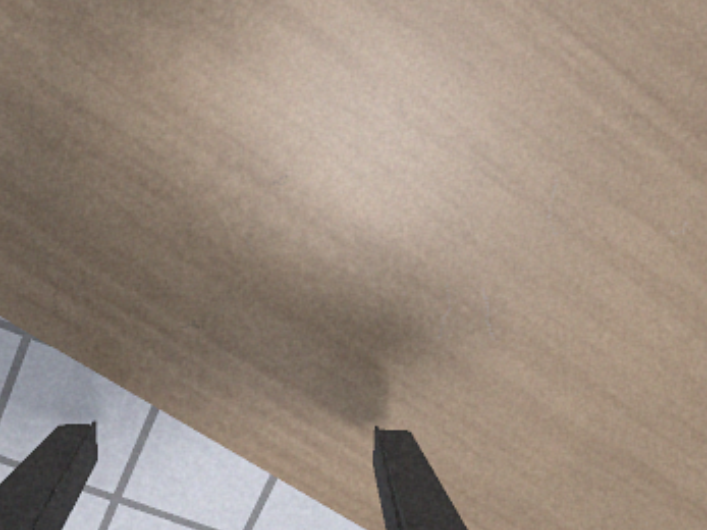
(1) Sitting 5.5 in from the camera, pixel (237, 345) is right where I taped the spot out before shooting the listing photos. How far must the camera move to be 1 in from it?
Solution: 4.5 in
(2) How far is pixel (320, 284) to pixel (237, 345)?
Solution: about 0.9 in
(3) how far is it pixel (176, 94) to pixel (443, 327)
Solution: about 2.9 in
